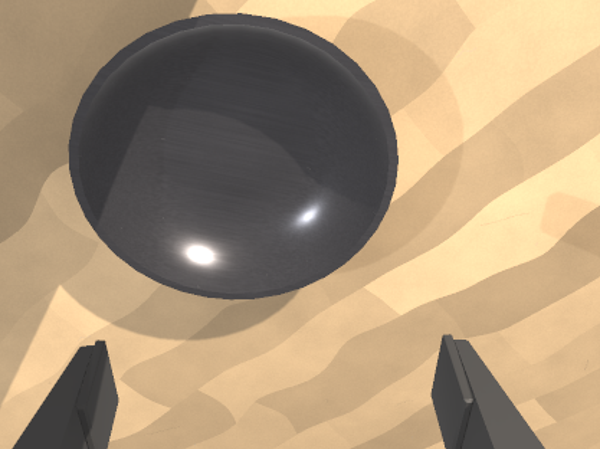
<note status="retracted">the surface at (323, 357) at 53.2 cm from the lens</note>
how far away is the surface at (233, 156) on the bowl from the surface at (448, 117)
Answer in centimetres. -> I get 7.6 cm.
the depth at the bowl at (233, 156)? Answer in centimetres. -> Maybe 22.3 cm.
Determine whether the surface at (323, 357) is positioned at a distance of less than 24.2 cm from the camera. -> No.
